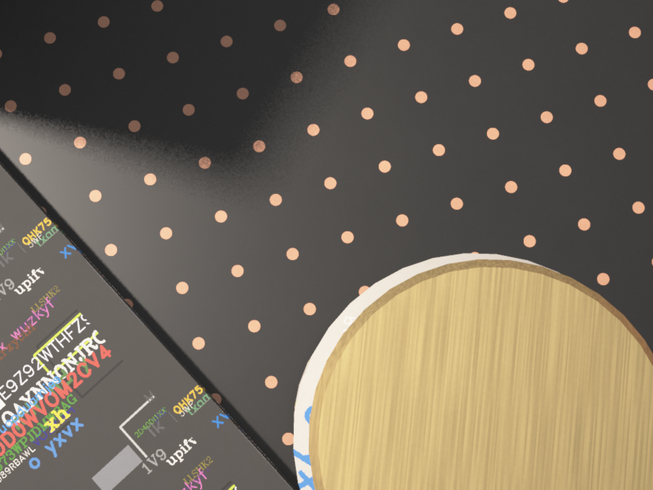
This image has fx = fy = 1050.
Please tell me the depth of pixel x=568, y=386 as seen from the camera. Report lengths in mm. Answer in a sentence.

The camera is 232 mm from pixel x=568, y=386.

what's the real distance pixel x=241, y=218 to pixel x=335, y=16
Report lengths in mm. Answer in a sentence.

They're about 79 mm apart.

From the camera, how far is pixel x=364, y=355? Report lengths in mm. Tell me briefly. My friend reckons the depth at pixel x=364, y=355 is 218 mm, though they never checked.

Depth: 232 mm.

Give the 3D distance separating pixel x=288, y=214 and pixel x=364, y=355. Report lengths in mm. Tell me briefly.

Somewhere around 134 mm.

